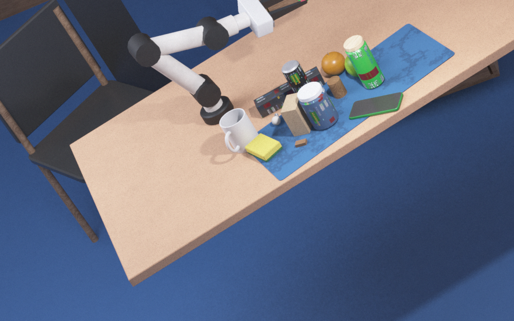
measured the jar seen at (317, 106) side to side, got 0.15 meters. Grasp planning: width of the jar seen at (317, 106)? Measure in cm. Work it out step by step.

Physical size ≈ 15.0 cm (as stated)
Answer: 15.0 cm
